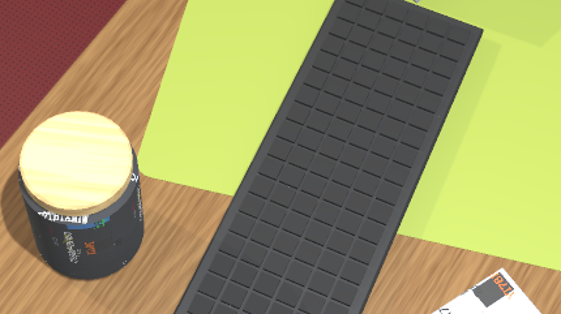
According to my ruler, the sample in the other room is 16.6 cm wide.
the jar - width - 8.3 cm
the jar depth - 86.6 cm
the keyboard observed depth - 98.8 cm
